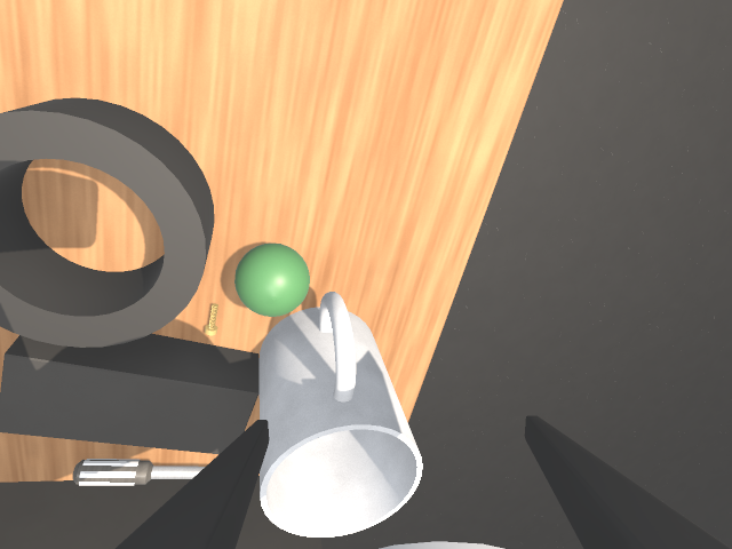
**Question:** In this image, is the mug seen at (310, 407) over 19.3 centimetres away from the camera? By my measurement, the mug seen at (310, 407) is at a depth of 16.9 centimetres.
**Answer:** no

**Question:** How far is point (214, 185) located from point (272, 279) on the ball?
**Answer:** Between point (272, 279) on the ball and point (214, 185), the distance is 5 centimetres.

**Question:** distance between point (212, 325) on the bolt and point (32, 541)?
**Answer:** Going straight from point (212, 325) on the bolt to point (32, 541) covers 40.1 centimetres.

